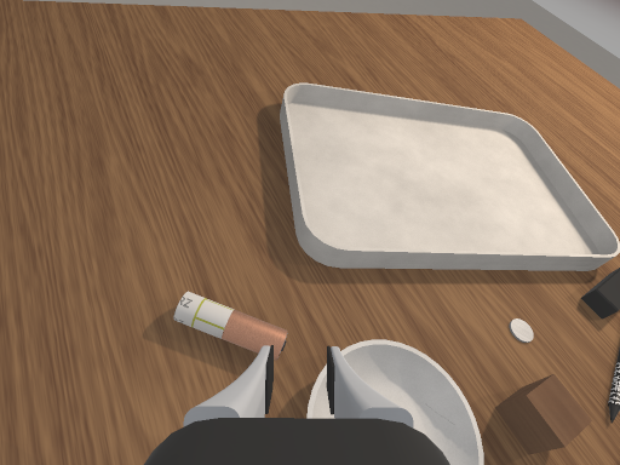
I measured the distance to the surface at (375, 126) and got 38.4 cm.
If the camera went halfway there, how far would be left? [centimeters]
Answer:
That would be 19.2 cm.
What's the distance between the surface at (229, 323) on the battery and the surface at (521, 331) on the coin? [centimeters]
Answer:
The segment joining the surface at (229, 323) on the battery and the surface at (521, 331) on the coin has a length of 20.9 cm.
